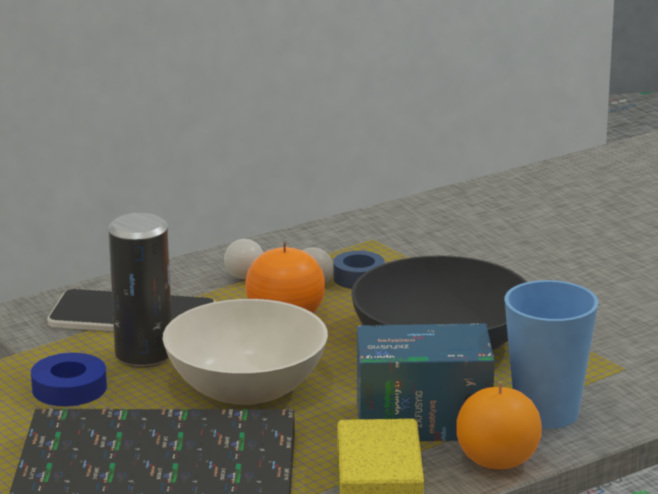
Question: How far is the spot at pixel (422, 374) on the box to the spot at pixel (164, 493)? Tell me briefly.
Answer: Looks like 0.8 ft.

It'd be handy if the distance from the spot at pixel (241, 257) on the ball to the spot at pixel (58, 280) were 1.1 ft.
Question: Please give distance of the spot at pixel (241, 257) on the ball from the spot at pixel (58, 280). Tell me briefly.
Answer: Estimated: 1.2 ft.

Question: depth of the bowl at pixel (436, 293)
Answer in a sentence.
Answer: Its depth is about 6.3 ft.

